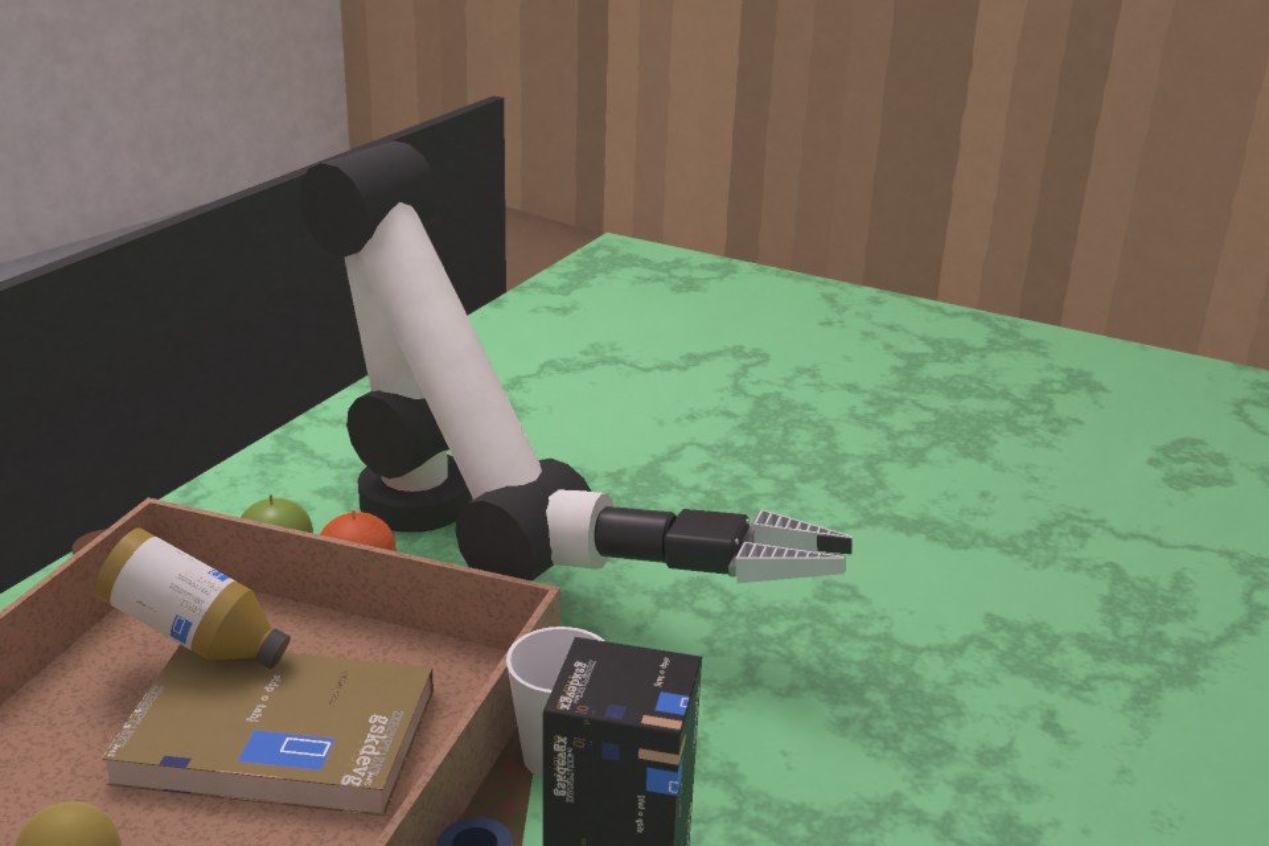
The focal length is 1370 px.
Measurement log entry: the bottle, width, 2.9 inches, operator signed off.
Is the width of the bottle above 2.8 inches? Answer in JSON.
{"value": true}

